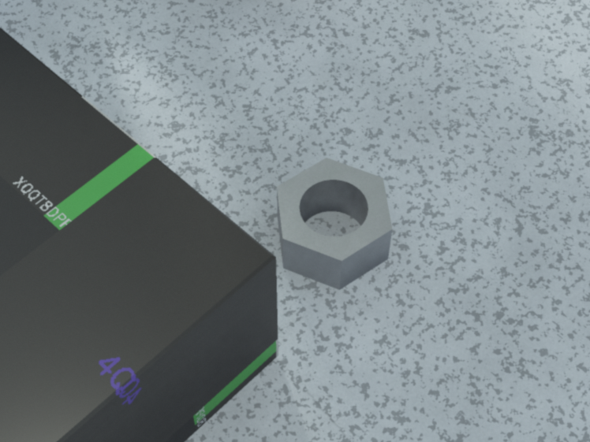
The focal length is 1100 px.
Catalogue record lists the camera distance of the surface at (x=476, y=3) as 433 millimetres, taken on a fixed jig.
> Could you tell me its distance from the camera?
433 millimetres
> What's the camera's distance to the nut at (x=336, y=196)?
371 millimetres
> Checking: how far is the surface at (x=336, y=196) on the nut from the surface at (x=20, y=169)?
109 millimetres
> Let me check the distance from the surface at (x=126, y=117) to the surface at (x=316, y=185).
82 millimetres
